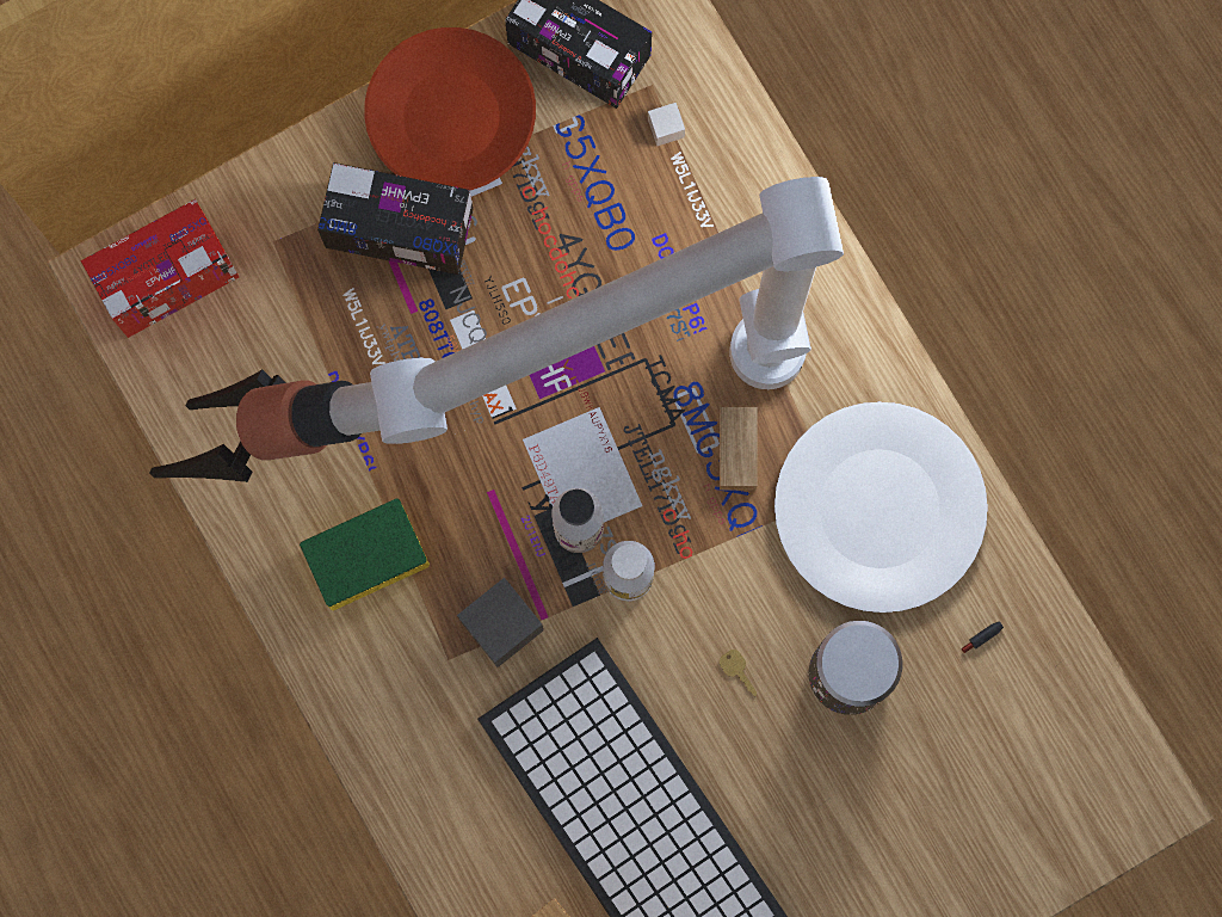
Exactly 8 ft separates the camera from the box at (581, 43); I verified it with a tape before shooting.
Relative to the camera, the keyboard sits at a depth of 7.8 ft.
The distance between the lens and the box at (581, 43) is 8 ft.
